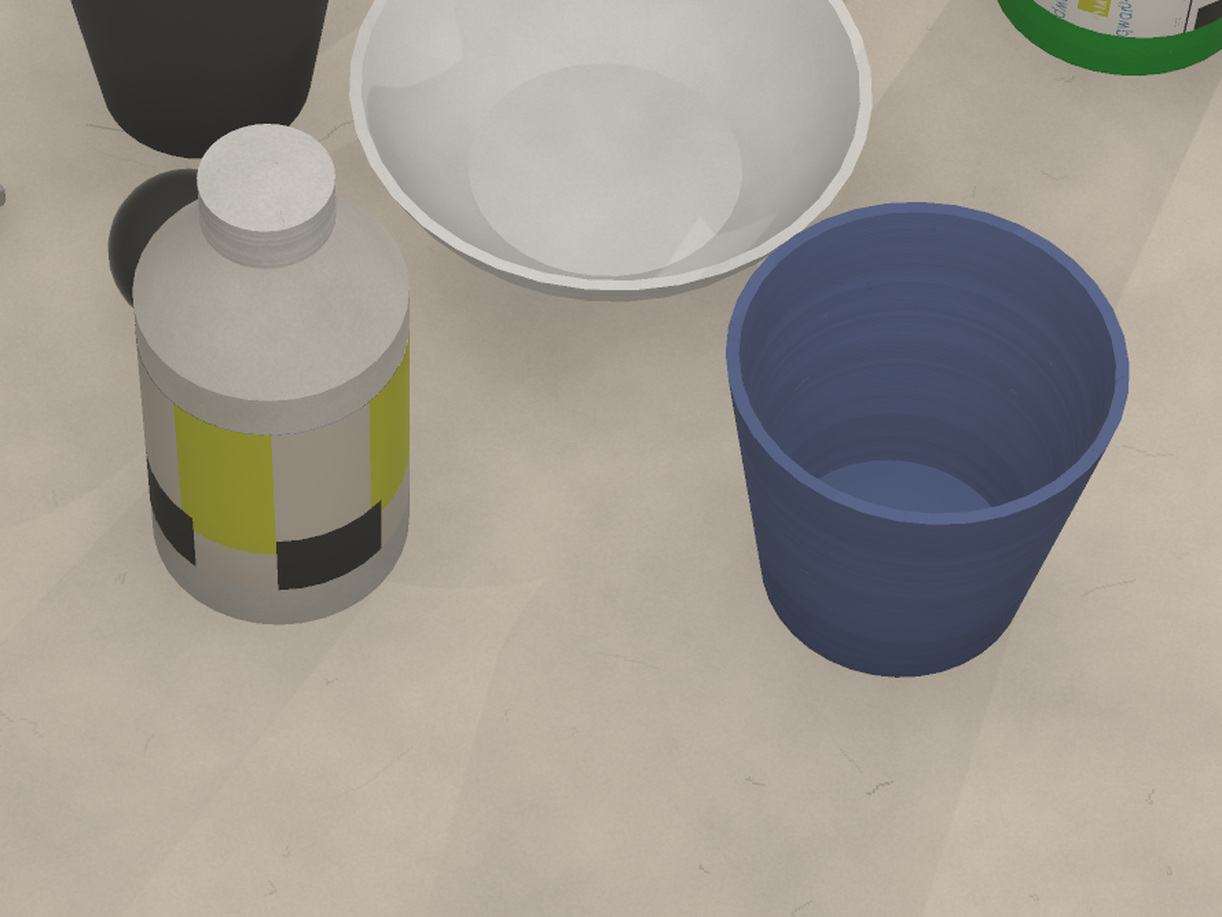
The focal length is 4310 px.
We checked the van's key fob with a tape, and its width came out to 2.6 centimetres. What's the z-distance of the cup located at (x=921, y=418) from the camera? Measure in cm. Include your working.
True span ≈ 8.6 cm
Edge pixels: (727, 334), (1066, 520)
Apparent span = √((1066 - 727)² + (520 - 334)²) = 387 px
Distance = focal length × true span / apparent span = 4310 × 8.6 / 387 = 95.8 cm
